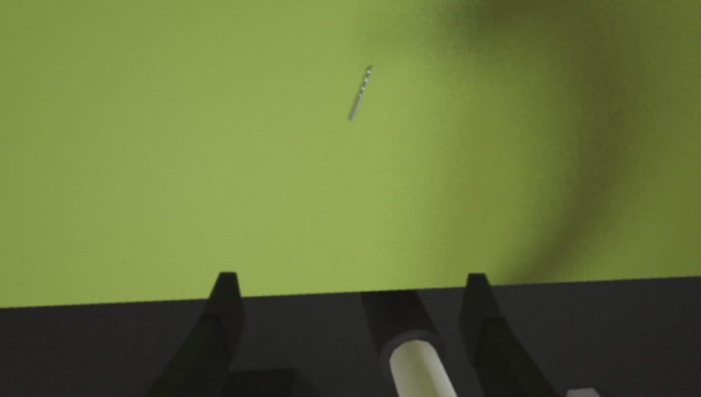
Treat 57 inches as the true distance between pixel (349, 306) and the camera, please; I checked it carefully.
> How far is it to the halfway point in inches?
28.5 inches
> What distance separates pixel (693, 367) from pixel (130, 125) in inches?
around 99.4 inches
